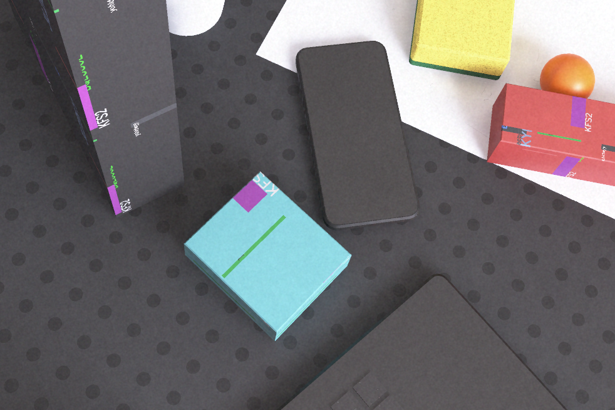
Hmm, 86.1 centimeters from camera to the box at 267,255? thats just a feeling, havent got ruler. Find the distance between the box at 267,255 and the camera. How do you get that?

Real size ≈ 8.7 cm
Opposite edges: (220, 208), (314, 299)
Size in pixels = √((314 − 220)² + (299 − 208)²) = 131 px
Focal length ≈ 990 px
Distance from the camera = focal length × real size ÷ size in pixels = 990 × 8.7 ÷ 131 = 65.7 cm
